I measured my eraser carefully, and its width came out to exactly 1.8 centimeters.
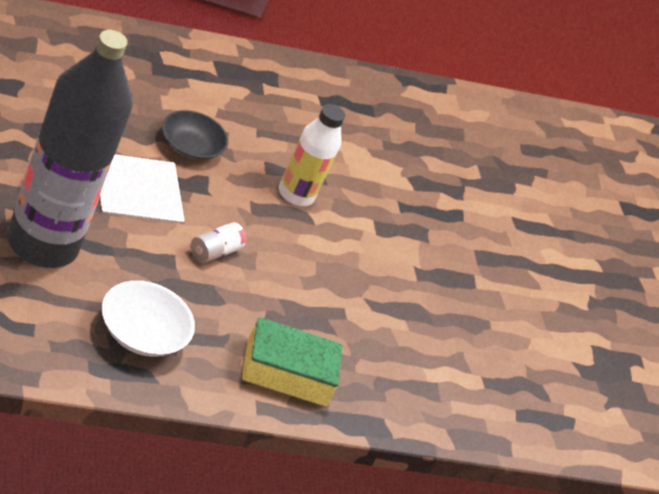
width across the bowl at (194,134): 8 centimeters.
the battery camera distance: 221 centimeters.
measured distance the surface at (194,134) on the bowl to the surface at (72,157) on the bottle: 39 centimeters.
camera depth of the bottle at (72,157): 203 centimeters.
